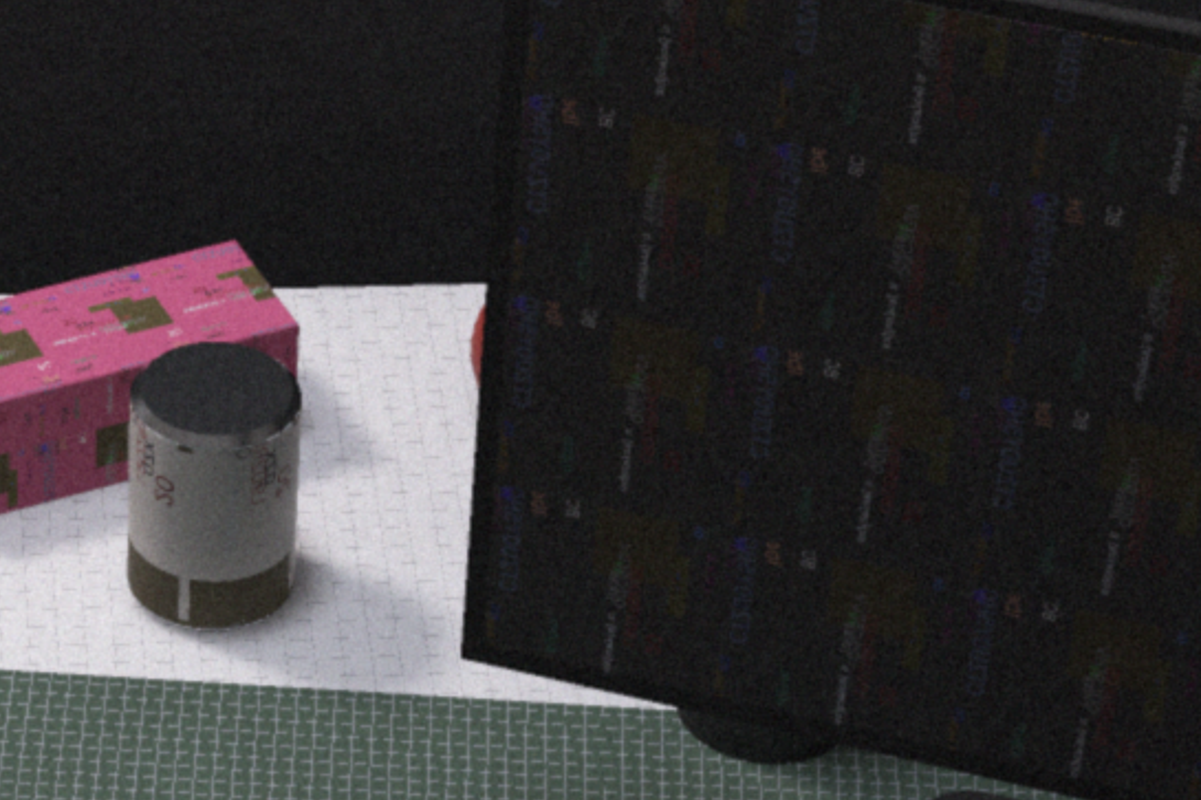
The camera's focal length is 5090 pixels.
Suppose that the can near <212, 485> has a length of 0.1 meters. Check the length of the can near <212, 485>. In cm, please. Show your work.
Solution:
Real size ≈ 10.0 cm (given)
Answer: 10.0 cm
